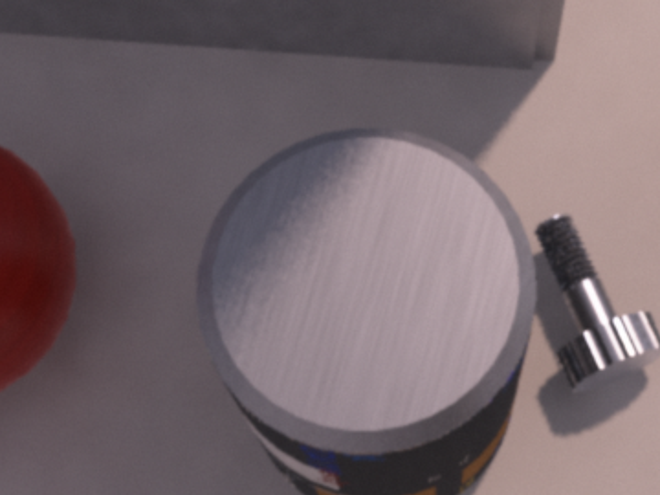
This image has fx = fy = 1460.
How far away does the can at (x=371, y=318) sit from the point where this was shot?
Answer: It's about 0.312 meters away.
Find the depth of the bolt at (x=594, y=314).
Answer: Its depth is about 0.401 meters.
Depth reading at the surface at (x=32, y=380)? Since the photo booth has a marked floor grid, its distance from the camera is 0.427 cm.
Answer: That 0.427 cm doesn't fit this picture. I'd estimate 0.427 meters.
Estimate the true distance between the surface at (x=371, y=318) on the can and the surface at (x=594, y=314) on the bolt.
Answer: ~0.11 meters
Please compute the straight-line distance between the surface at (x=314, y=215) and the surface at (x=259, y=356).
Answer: roughly 0.033 meters
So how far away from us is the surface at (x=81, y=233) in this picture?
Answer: I'd say 0.44 meters.
